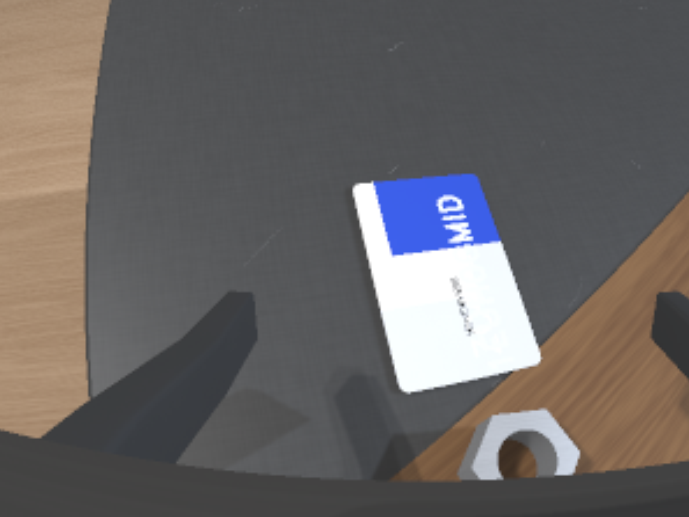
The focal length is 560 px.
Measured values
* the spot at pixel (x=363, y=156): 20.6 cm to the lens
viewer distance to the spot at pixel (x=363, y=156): 20.6 cm
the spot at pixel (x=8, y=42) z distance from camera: 122.6 cm
